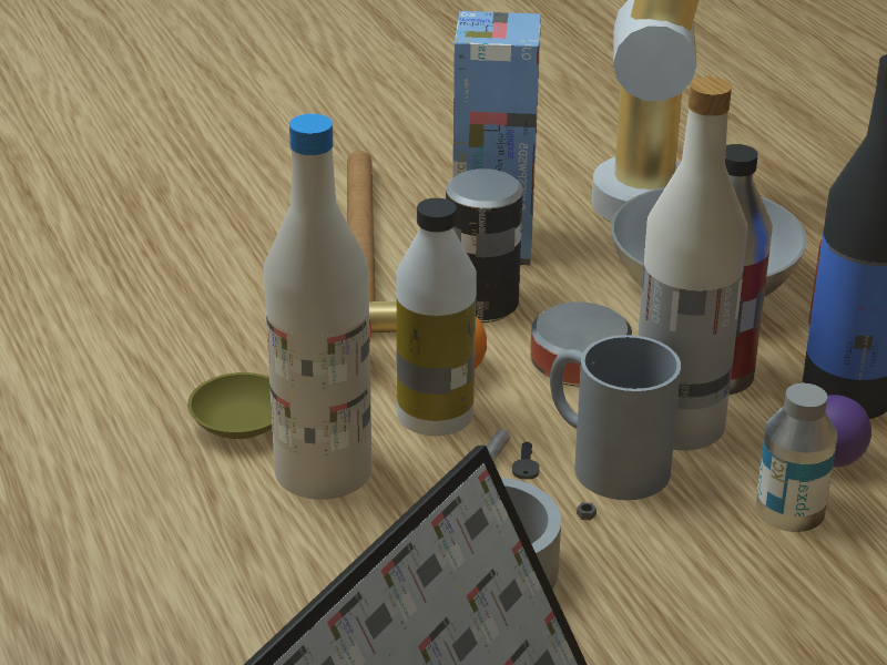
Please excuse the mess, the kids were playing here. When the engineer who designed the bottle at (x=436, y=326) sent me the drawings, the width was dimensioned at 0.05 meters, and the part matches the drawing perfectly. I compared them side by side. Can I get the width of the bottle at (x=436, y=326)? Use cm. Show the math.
Actual size = 5.0 cm, as given
Answer: 5.0 cm
